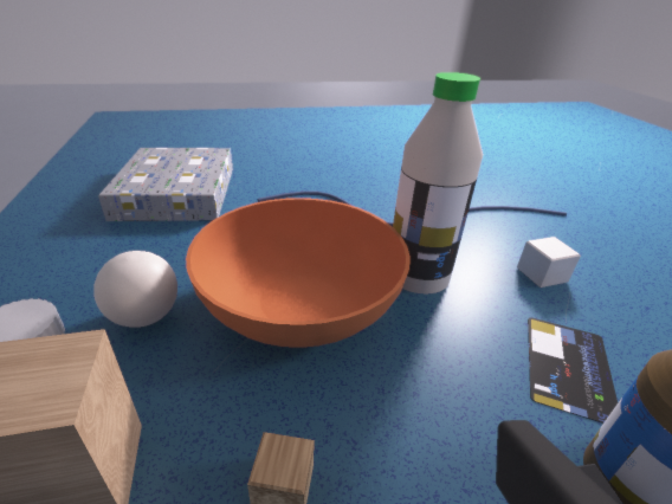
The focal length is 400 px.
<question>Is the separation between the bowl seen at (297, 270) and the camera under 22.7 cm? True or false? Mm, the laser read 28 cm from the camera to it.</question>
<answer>False.</answer>
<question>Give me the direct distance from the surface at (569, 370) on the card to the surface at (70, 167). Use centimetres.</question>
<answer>Around 47.5 cm.</answer>
